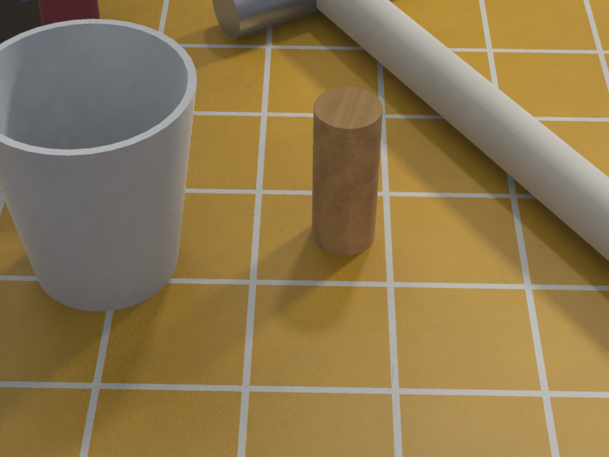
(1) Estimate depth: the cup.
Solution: That's 41.4 centimeters.
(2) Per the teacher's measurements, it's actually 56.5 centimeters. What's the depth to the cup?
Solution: The camera is 56.5 centimeters from the cup.
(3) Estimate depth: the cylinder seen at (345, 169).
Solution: It's 62.3 centimeters away.
